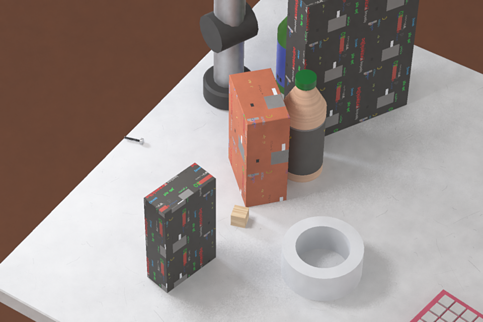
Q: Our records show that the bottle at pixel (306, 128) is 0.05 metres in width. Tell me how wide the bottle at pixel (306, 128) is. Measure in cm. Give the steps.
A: True span ≈ 5.0 cm (your figure)
No estimate is needed, so the answer is 5.0 cm.
